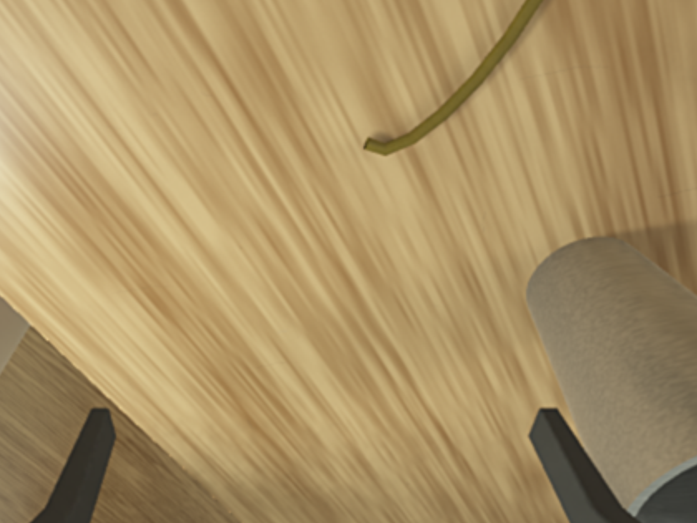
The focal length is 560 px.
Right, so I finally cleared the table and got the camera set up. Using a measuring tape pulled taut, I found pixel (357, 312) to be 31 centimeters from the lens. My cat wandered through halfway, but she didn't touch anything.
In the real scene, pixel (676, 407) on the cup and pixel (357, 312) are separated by 15.5 centimeters, point to point.
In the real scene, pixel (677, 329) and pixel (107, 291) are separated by 26.1 centimeters, point to point.
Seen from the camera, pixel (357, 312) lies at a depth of 31 centimeters.
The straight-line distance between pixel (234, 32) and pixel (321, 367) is 18.8 centimeters.
